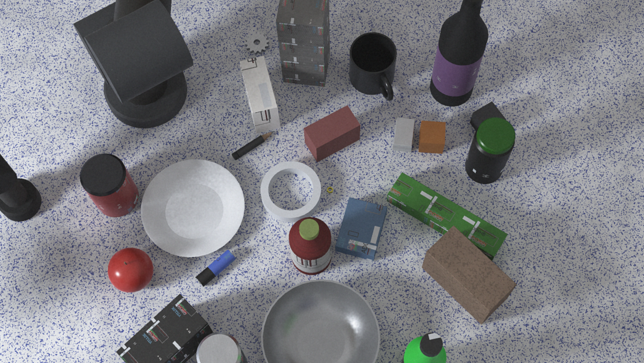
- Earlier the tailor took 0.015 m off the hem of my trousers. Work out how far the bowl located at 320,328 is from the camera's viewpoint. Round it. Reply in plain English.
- Its depth is about 1.5 m.
